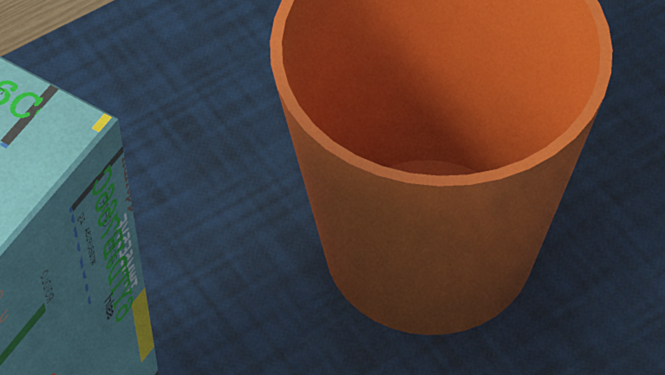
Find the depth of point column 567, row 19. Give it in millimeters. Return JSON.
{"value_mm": 530}

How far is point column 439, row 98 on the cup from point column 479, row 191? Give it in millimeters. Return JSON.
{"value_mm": 94}

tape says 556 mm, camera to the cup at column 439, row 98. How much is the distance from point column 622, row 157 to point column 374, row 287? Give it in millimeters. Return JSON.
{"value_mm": 95}

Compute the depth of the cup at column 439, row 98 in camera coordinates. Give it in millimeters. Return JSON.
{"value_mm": 556}

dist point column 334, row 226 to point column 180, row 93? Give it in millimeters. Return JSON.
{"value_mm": 101}

